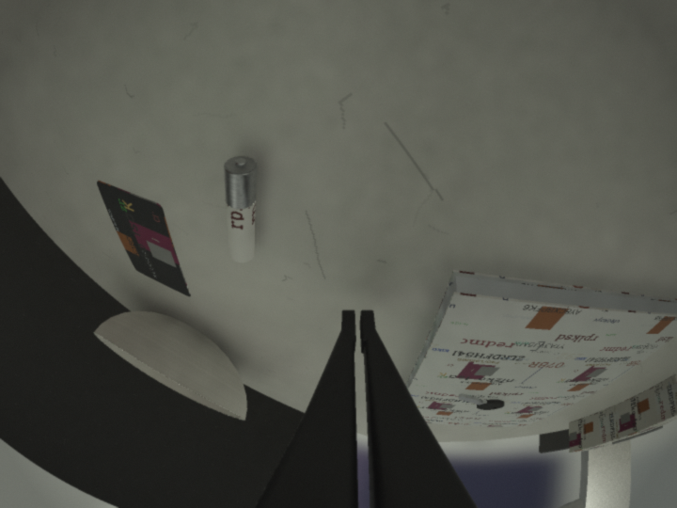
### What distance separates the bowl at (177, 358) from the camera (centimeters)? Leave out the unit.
17.2

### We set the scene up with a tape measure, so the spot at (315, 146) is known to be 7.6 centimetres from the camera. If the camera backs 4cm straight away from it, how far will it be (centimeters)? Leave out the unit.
11.6

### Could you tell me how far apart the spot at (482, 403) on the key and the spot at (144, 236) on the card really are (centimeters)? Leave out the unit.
24.9

